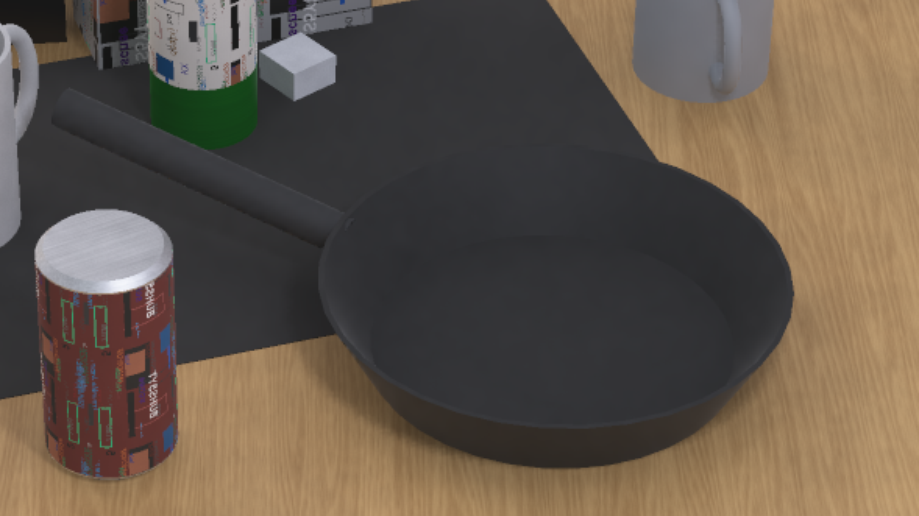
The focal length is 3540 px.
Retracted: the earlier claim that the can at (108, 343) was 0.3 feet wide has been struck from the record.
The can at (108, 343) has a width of 0.2 feet.
